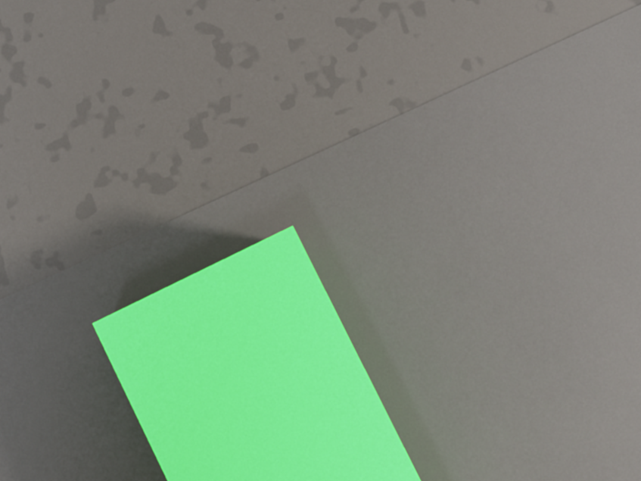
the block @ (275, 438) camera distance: 286 mm
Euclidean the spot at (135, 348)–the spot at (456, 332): 65 mm
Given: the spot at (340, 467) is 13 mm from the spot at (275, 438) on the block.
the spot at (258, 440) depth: 282 mm
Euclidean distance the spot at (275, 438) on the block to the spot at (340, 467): 13 mm
